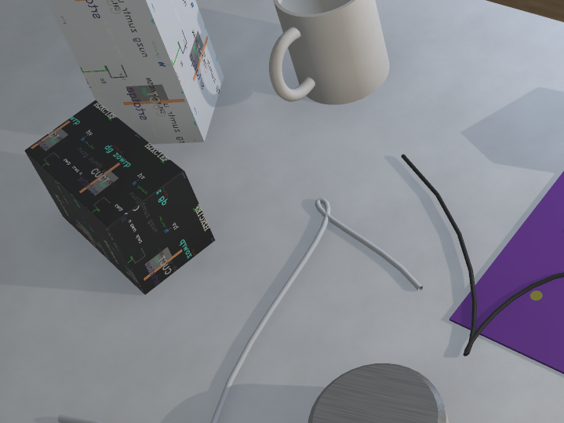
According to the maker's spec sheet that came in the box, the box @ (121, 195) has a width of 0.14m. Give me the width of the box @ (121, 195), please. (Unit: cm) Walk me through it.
Real span = 14.0 cm (given)
Answer: 14.0 cm
